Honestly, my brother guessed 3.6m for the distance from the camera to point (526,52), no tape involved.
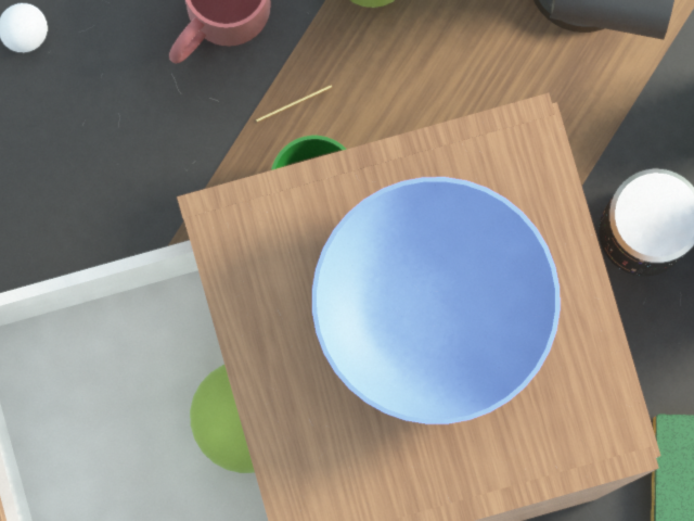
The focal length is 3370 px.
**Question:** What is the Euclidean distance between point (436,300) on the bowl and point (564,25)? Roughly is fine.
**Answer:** About 0.6m, straight-line.

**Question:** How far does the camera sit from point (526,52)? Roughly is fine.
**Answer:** Estimated at 2.8m.

